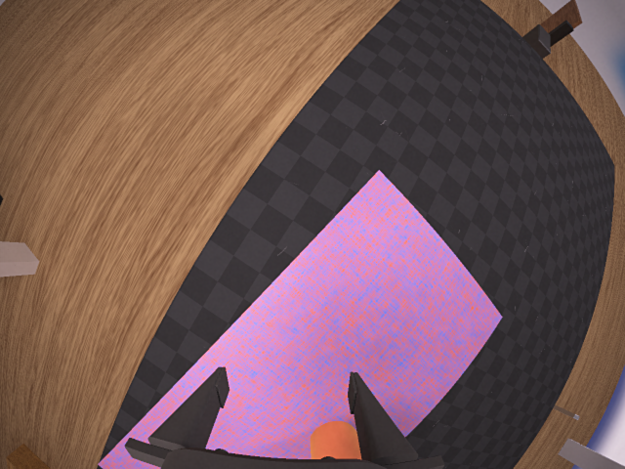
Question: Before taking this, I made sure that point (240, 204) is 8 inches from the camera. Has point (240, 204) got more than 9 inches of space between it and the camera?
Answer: no

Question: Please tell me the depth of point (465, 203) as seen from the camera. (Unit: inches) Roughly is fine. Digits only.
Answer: 9

